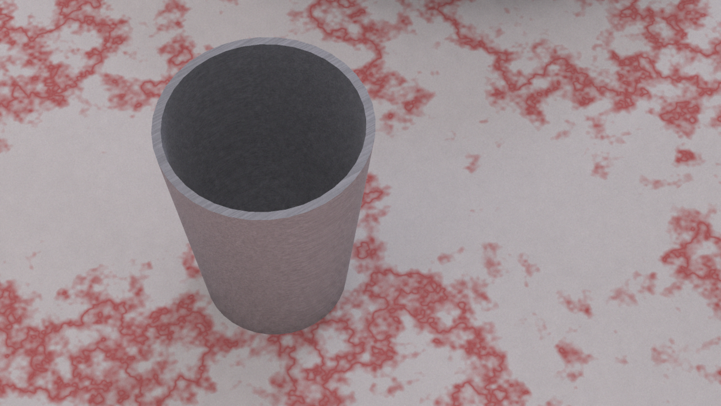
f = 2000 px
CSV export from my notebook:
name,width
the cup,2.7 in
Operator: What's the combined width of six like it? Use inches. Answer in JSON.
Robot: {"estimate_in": 16.2}
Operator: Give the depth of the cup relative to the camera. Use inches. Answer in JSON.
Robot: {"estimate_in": 28}
